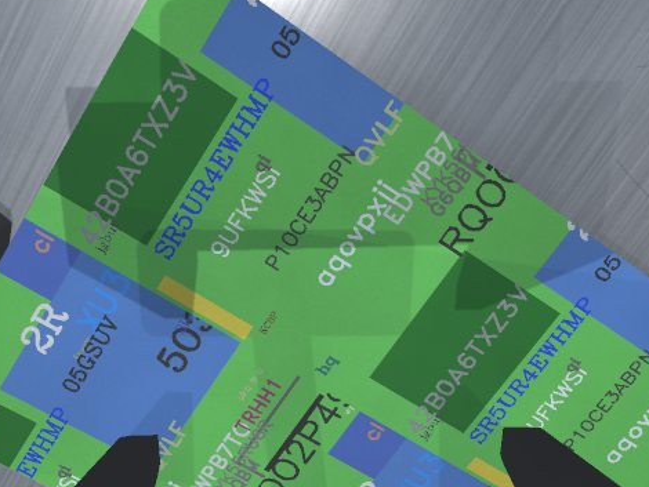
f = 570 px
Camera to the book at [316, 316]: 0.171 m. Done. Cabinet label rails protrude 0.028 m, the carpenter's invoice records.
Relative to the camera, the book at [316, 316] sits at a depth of 0.171 m.
